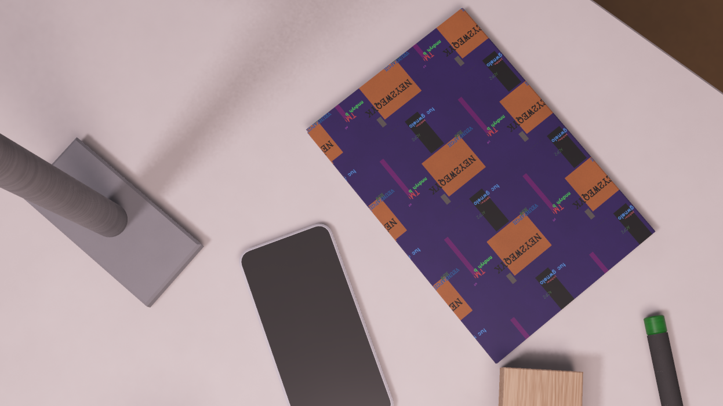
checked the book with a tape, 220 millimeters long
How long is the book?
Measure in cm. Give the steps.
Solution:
Real size = 22.0 cm (from the question)
There's nothing to calculate: the length is 22.0 cm.
